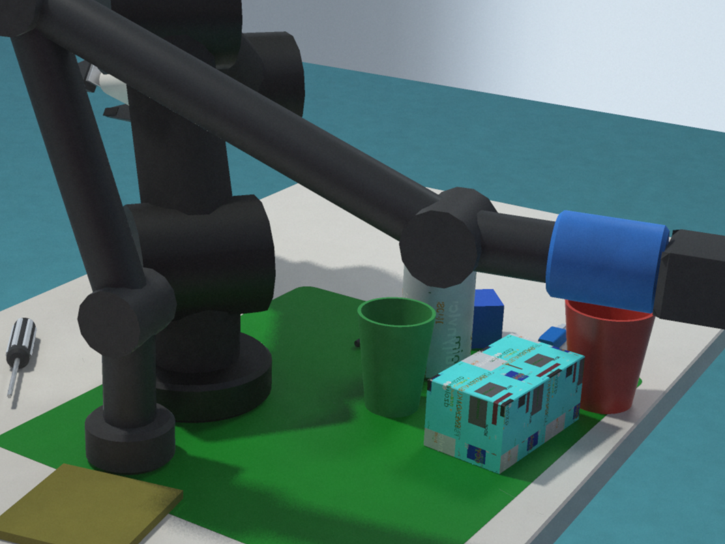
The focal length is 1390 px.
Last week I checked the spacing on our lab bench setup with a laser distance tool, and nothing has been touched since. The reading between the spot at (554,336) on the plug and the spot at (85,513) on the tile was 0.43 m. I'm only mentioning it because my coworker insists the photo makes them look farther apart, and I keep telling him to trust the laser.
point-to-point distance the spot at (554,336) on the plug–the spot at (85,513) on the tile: 0.43 m
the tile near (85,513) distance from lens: 0.84 m
